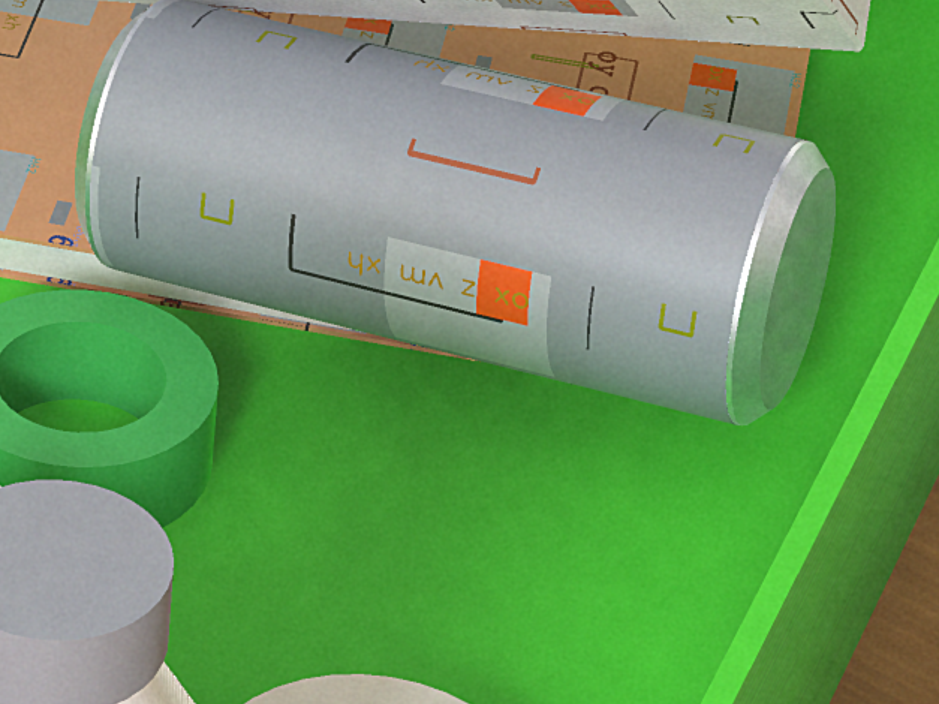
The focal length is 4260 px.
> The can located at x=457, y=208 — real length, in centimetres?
13.9
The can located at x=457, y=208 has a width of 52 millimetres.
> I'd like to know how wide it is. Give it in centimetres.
5.2
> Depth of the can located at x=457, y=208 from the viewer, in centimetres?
76.3
